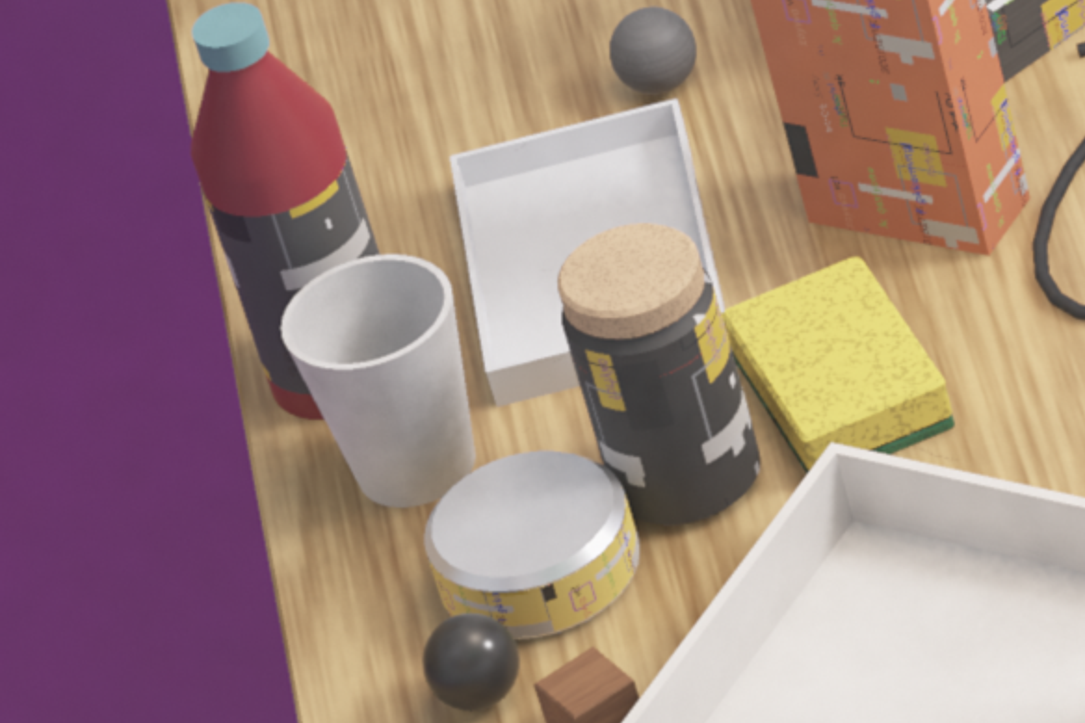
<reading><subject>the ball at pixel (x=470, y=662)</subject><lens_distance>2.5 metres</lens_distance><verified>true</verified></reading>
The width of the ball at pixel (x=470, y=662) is 0.04 metres.
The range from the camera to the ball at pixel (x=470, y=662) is 2.5 metres.
